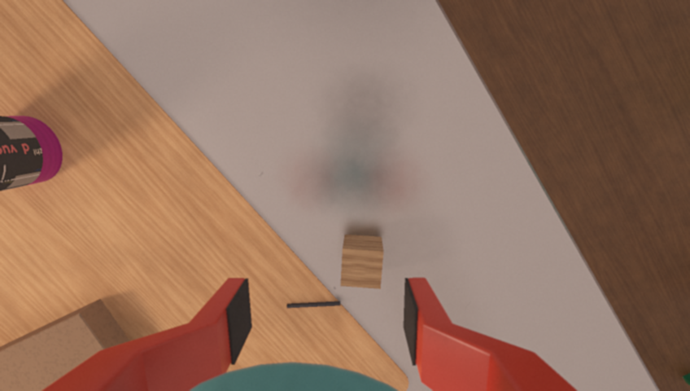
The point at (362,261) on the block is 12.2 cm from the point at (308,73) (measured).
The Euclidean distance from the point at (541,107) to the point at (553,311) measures 104.4 cm.
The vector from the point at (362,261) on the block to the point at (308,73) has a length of 12.2 cm.
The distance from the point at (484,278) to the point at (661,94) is 127 cm.
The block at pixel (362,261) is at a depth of 21.6 cm.
